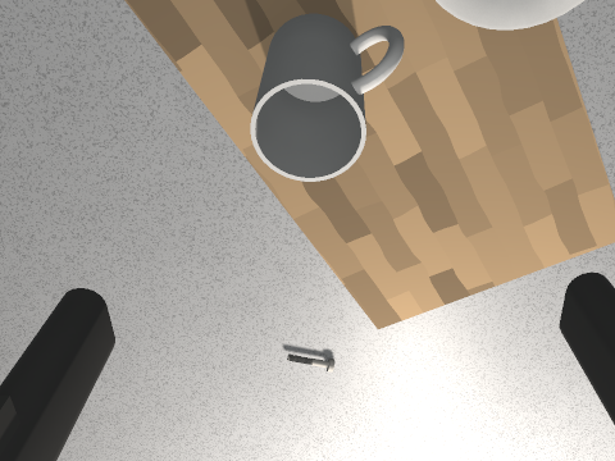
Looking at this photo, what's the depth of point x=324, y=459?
around 80 centimetres
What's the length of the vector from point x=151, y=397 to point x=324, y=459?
around 25.4 centimetres
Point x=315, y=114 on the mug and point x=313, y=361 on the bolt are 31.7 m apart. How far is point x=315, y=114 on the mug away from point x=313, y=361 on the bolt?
Roughly 31.7 centimetres. The 31.7 m figure must have the wrong number or unit.
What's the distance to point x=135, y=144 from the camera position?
around 49.7 centimetres
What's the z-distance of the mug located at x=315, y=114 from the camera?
around 44.2 centimetres
